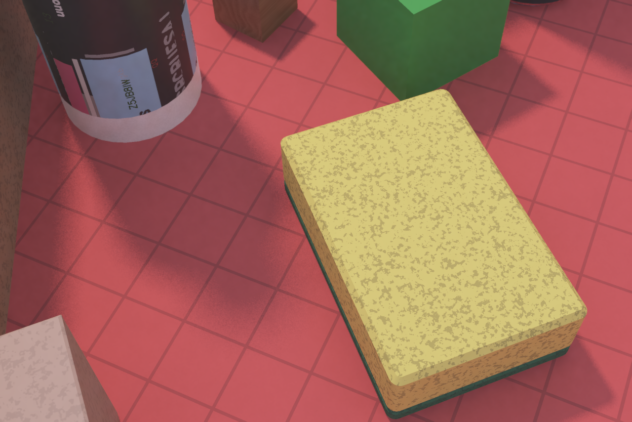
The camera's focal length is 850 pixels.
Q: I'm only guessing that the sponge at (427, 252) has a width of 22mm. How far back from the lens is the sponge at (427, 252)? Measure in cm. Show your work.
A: Actual size ≈ 7.2 cm
Edge pixels: (329, 288), (519, 203)
Size in pixels = √((519 − 329)² + (288 − 203)²) = 208 px
Depth = focal length × actual size / size in pixels = 850 × 7.2 / 208 = 29.4 cm
